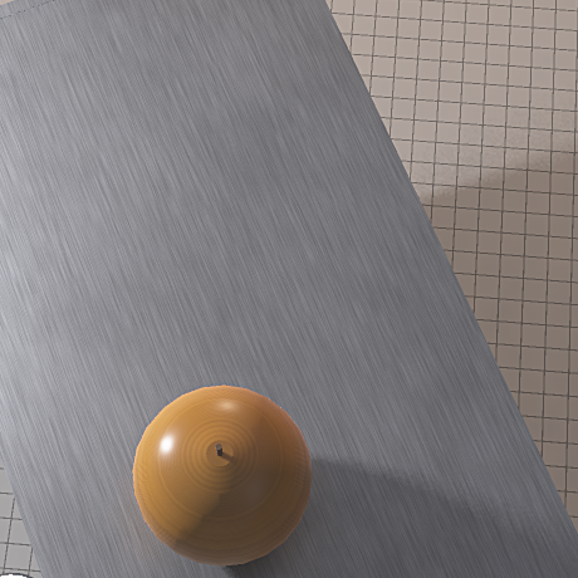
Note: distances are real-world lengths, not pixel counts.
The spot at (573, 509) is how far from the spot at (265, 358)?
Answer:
507 mm
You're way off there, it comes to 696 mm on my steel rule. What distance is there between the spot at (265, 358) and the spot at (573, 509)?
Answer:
696 mm
